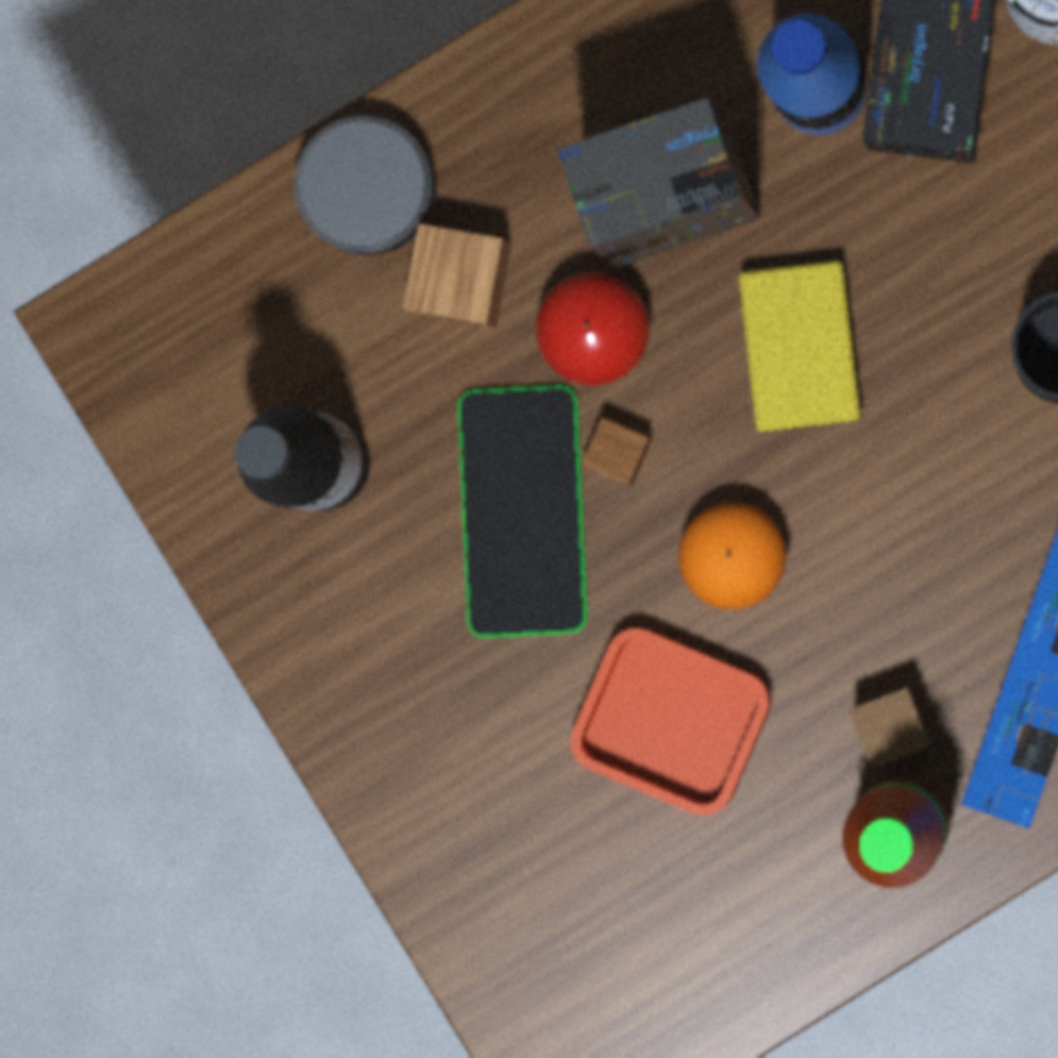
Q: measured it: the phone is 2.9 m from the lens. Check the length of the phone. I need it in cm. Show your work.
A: Distance from the camera = 290.0 cm (your figure)
Edges: (516, 389), (528, 634)
Apparent size = √((528 − 516)² + (634 − 389)²) = 245 px
Focal length ≈ 4850 px
Actual size = distance from the camera × apparent size / focal length = 290.0 × 245 / 4850 = 14.6 cm
